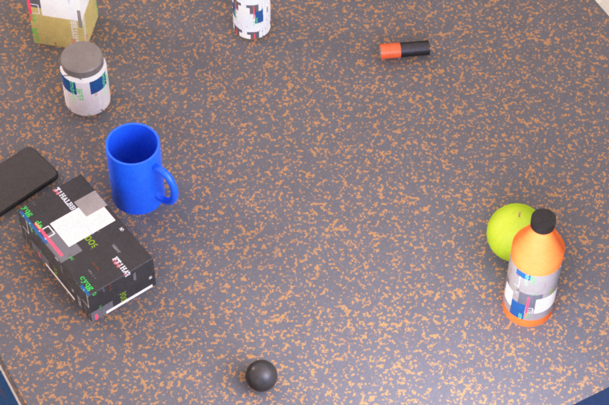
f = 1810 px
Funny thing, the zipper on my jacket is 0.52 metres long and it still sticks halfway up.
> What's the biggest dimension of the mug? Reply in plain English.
The overall length of the mug works out to 0.12 metres.
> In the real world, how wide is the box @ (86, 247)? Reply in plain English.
The true width of the box @ (86, 247) is 0.11 metres.
